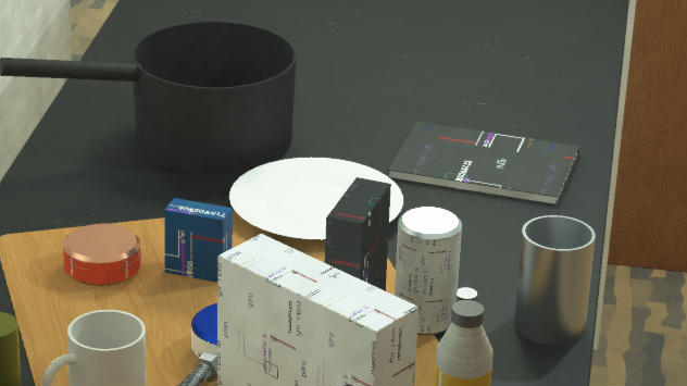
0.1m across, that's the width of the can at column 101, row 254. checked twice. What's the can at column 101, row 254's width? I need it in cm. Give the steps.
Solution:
Actual size ≈ 10.0 cm (given)
There's nothing to calculate: the width is 10.0 cm.
